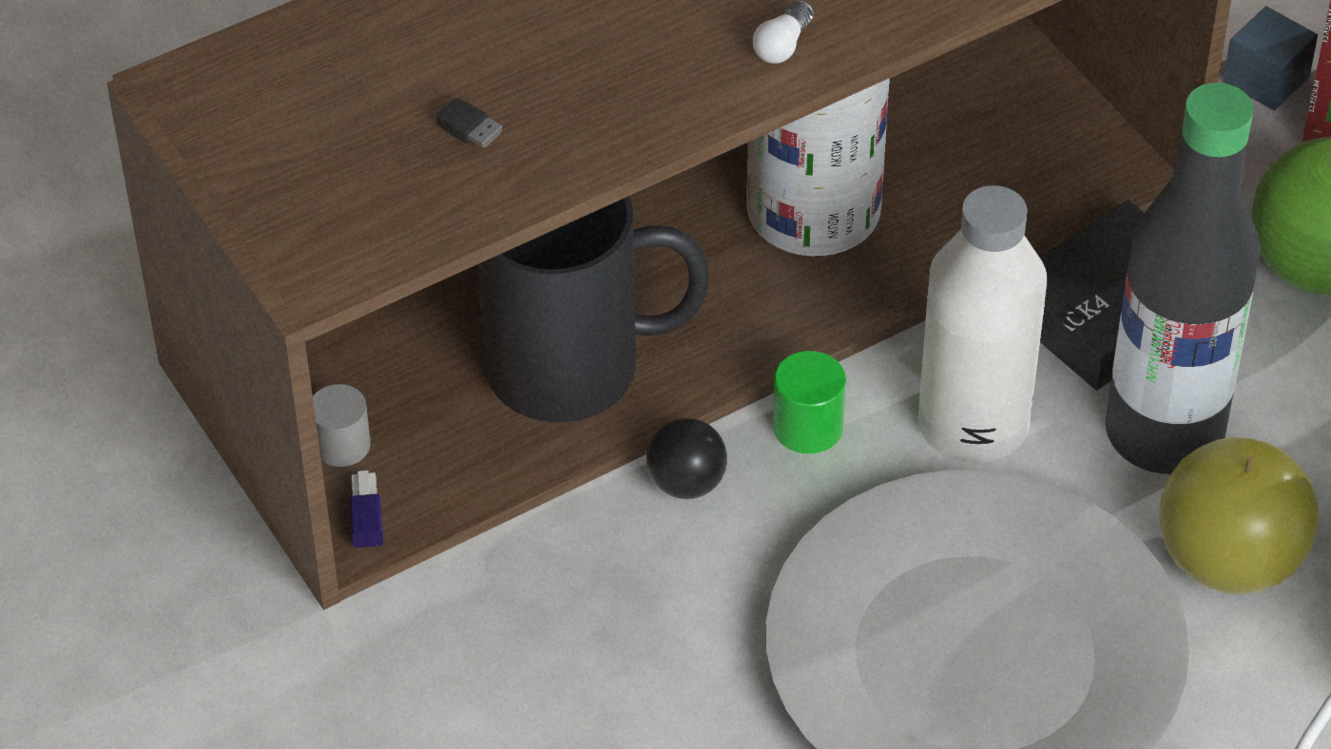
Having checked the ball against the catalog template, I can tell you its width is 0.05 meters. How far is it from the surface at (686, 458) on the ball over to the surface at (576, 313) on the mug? 0.11 meters
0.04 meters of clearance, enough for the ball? nope
